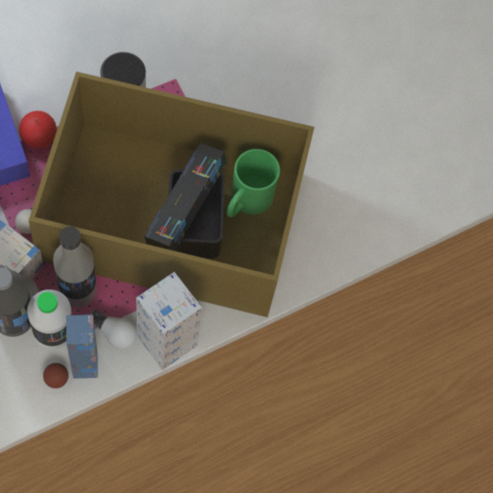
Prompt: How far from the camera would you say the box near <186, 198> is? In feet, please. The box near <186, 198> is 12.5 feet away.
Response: 12.5 feet

